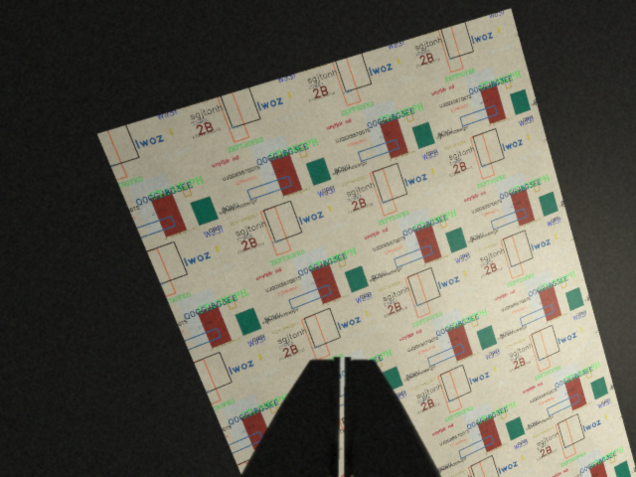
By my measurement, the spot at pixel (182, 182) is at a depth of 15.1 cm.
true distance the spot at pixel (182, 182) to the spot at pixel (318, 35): 7.1 cm
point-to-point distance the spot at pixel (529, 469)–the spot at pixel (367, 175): 14.4 cm
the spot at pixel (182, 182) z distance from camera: 15.1 cm
